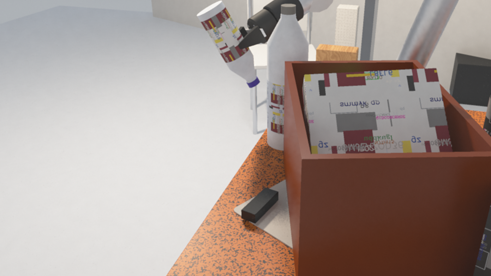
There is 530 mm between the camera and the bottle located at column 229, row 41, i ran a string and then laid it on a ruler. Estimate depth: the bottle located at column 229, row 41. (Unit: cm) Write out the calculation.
Depth = 53.0 cm (given)
Answer: 53.0 cm
